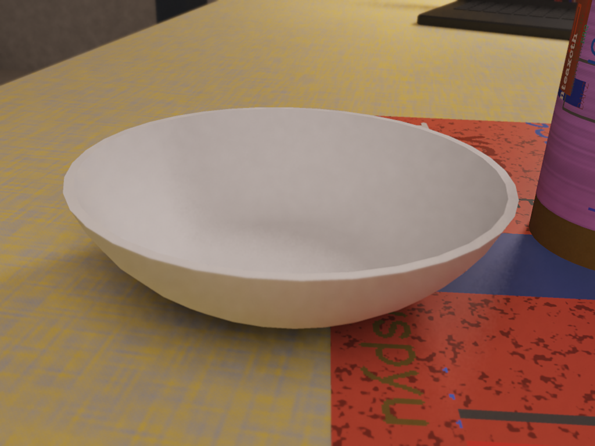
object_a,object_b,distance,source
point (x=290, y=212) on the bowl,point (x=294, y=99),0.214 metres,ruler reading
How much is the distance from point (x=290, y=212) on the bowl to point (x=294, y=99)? 0.214 metres
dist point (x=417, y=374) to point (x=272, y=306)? 0.055 metres
